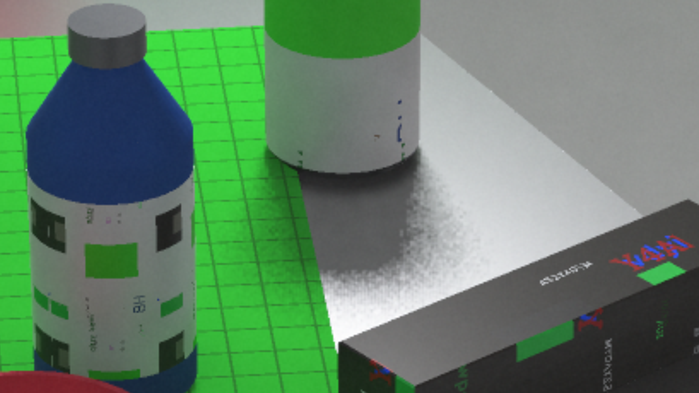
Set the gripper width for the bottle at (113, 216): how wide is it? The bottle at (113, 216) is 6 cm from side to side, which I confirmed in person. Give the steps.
Actual span = 6.0 cm (your figure)
There's nothing to calculate: the width is 6.0 cm.
